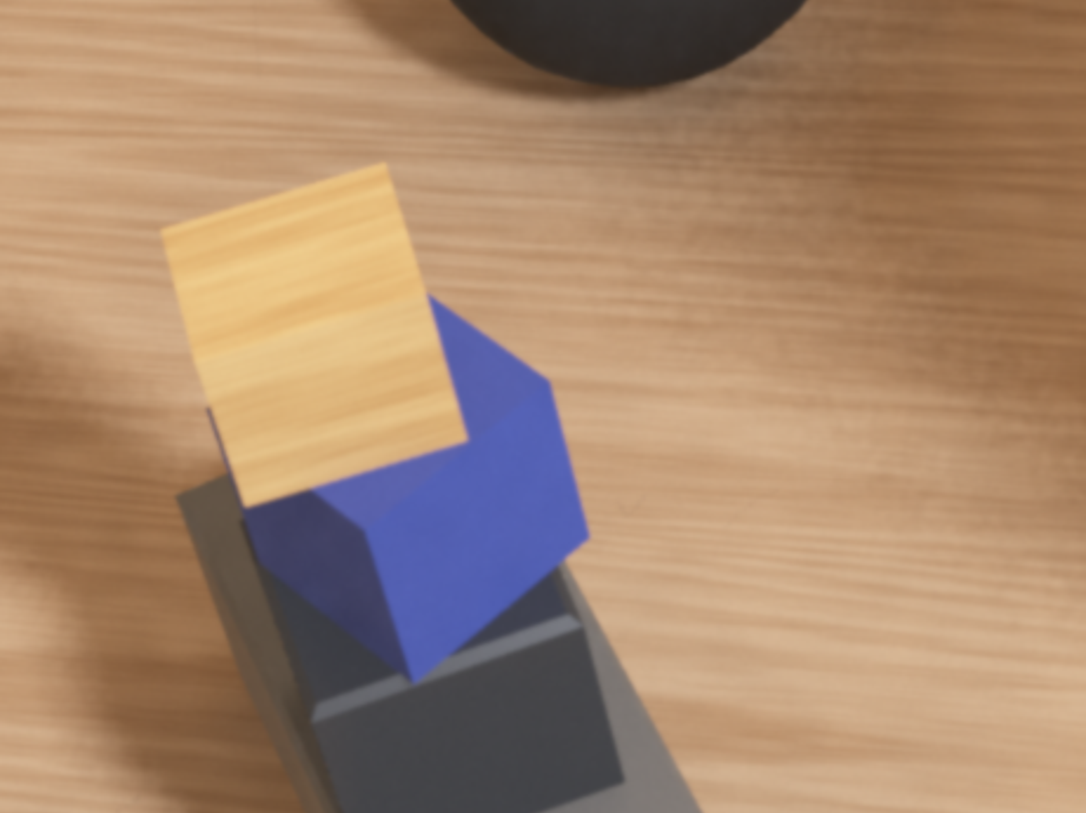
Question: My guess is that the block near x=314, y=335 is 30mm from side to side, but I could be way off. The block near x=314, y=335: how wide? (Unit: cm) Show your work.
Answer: Depth ≈ 49.2 cm
Edges: (199, 369), (427, 301)
Size in the image = √((427 − 199)² + (369 − 301)²) = 238 px
Focal length ≈ 4560 px
True size = depth × size in the image ÷ focal length = 49.2 × 238 ÷ 4560 = 2.6 cm
